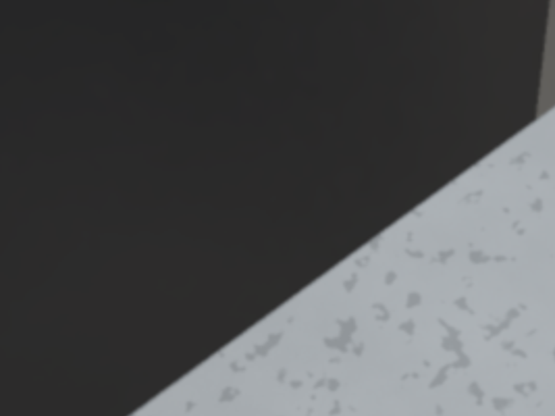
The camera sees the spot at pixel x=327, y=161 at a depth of 29.8 in.
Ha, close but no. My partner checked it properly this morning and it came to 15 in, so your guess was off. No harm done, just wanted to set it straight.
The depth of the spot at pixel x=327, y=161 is 15 in.
